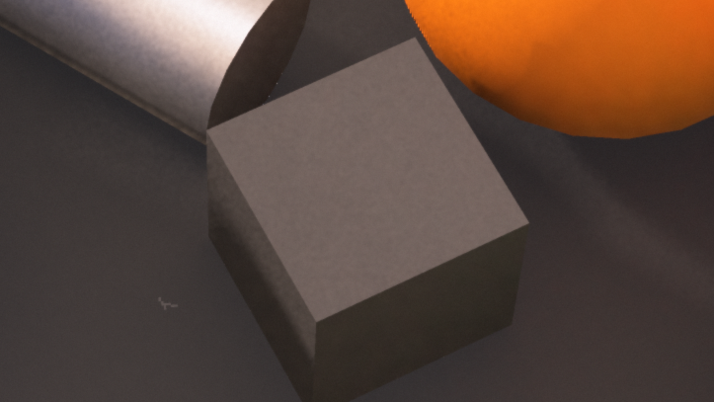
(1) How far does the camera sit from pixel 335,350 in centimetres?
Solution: 42.8 centimetres
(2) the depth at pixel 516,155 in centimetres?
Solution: 46.5 centimetres
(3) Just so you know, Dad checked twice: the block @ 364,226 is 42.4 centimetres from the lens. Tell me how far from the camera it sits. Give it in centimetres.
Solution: 42.4 centimetres
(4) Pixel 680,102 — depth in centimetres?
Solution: 43.7 centimetres
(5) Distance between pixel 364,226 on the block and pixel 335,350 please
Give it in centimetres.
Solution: 1.7 centimetres
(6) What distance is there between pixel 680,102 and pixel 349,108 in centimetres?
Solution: 4.5 centimetres
